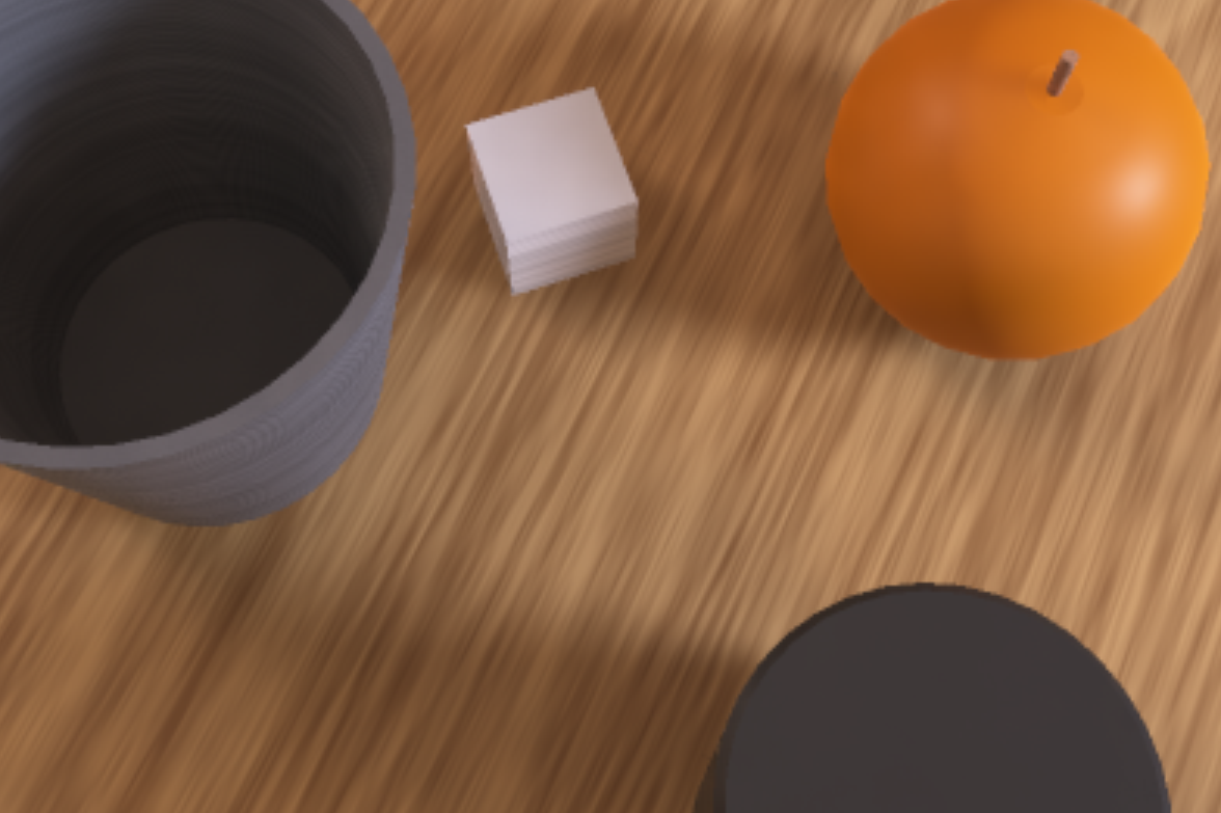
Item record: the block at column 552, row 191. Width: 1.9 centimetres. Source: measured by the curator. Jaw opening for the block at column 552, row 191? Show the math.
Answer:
Actual span = 1.9 cm (from the question)
There's nothing to calculate: the width is 1.9 cm.
